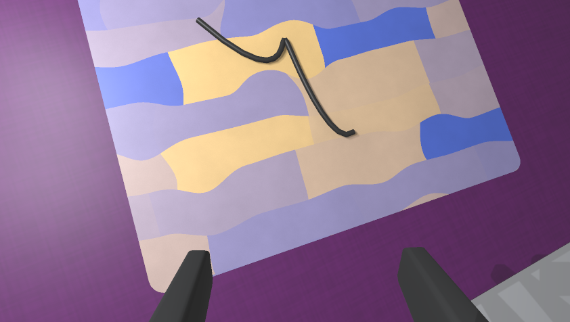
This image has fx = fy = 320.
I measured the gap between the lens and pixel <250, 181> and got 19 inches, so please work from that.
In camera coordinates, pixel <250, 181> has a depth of 19 inches.
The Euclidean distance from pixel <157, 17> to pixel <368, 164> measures 15.9 inches.
